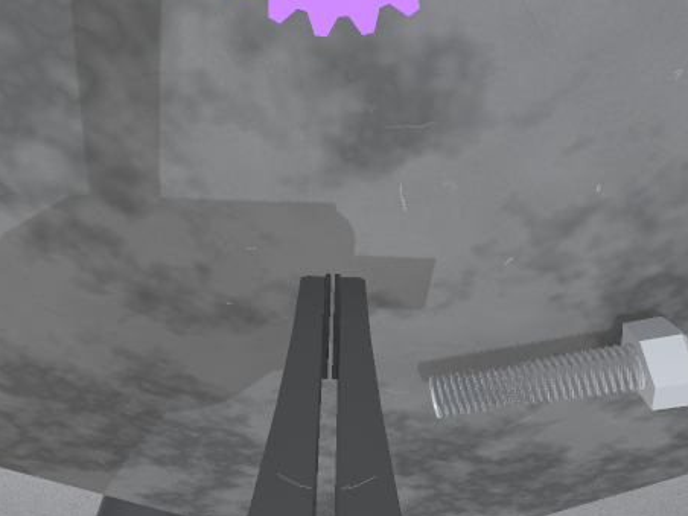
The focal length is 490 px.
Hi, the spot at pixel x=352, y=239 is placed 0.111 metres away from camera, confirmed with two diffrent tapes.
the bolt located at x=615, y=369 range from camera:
0.125 metres
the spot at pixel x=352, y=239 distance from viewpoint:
0.111 metres
